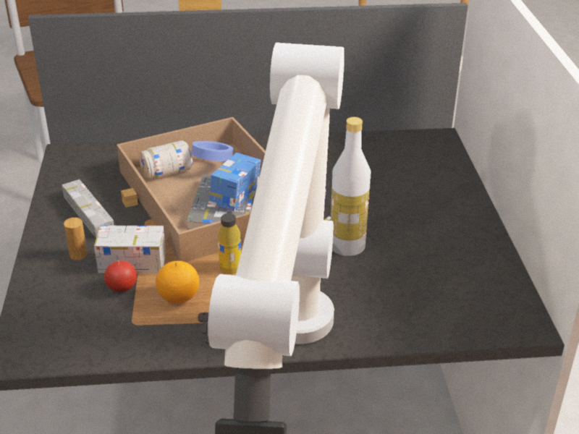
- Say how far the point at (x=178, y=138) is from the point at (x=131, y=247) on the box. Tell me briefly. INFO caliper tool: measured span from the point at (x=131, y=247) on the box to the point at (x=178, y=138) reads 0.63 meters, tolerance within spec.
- You said it's 0.63 meters.
